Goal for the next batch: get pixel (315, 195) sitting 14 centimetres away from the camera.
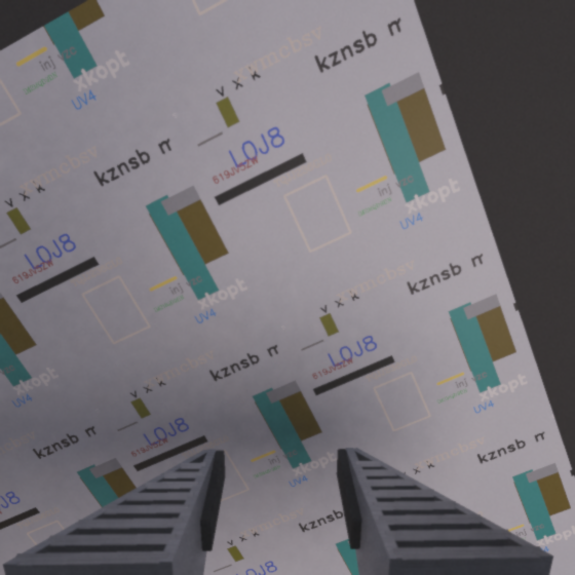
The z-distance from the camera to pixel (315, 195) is 12 centimetres.
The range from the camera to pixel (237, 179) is 12 centimetres.
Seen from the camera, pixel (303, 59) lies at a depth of 11 centimetres.
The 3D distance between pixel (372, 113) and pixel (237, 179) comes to 4 centimetres.
